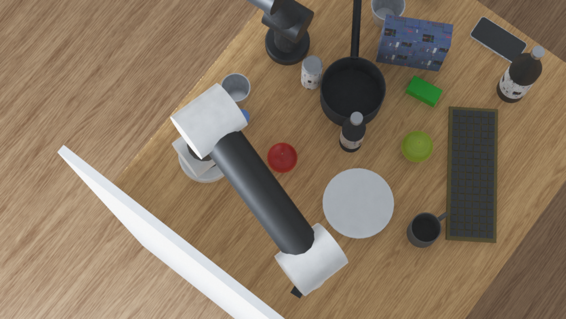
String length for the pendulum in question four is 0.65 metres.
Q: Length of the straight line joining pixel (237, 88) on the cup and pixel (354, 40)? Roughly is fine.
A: It's about 0.3 metres.
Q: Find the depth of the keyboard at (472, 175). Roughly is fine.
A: 2.6 metres or so.
